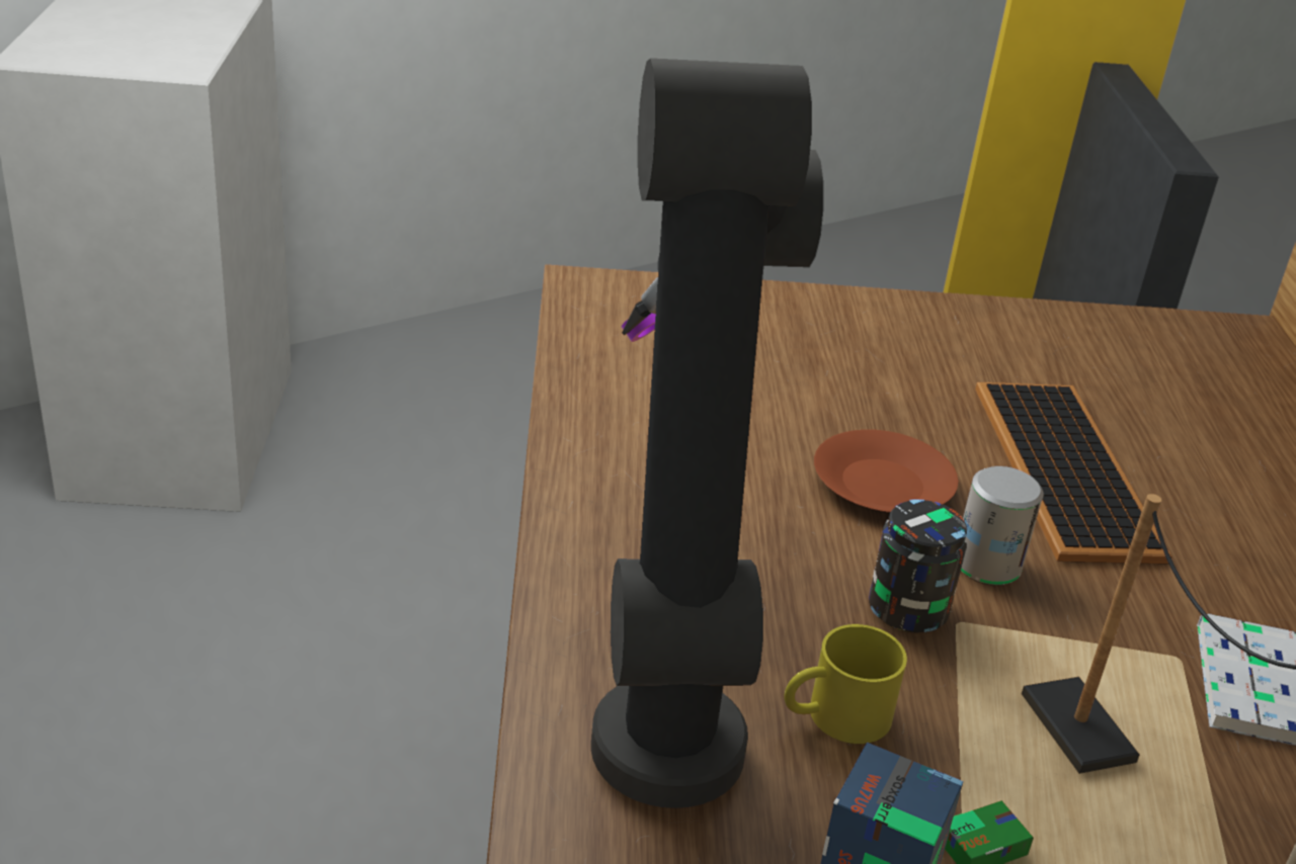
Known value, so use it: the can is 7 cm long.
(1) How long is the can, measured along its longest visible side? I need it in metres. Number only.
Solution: 0.07
